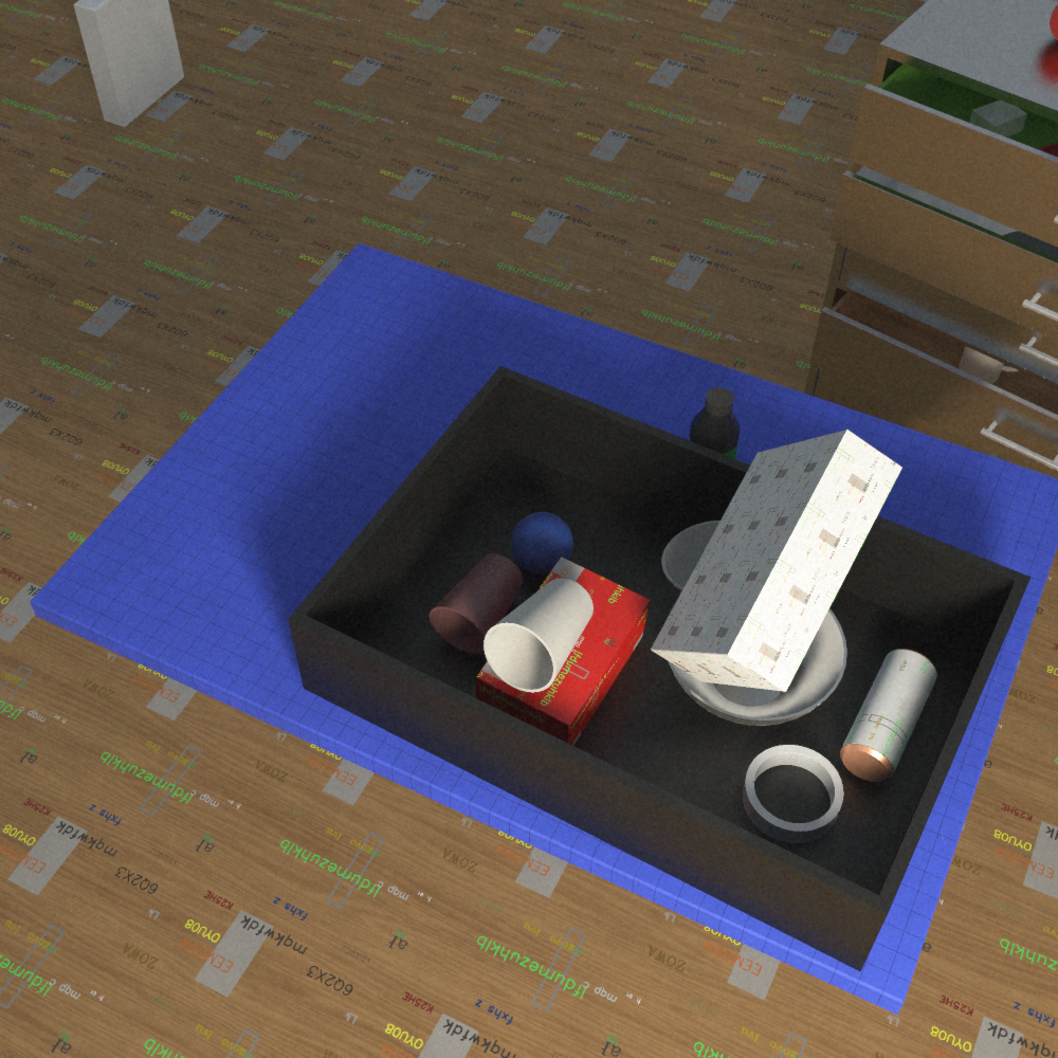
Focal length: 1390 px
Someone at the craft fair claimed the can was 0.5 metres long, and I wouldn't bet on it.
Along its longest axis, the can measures 0.14 metres.
